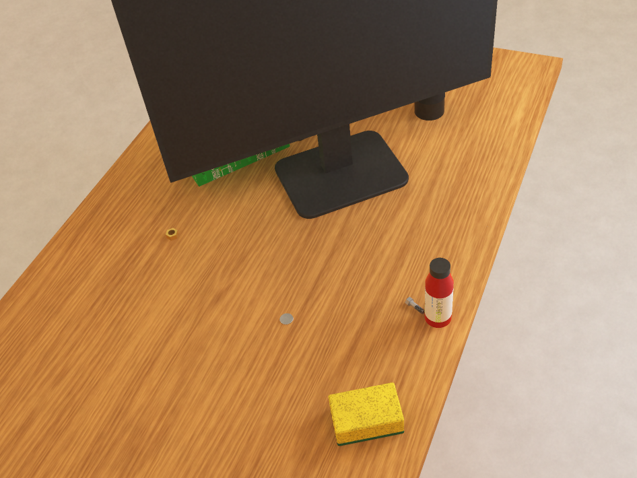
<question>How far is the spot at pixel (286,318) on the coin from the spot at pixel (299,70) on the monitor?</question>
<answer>40.3 cm.</answer>
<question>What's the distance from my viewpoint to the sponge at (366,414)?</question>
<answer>107.6 cm.</answer>
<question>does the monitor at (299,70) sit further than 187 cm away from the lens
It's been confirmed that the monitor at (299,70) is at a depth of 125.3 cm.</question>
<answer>Nope.</answer>
